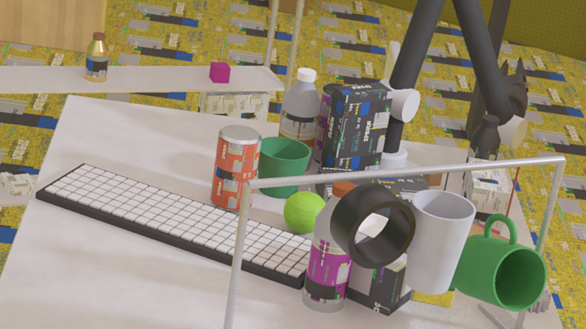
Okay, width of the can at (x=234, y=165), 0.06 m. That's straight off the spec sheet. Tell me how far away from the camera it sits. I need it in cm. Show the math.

Real span = 6.0 cm (given)
Endpoints: (214, 165), (256, 171)
Span in pixels = sqrt((256 - 214)^2 + (171 - 165)^2) = 42 px
Focal length: about 1330 px
Depth = focal length * real span / span in pixels = 1330 * 6.0 / 42 = 190.0 cm
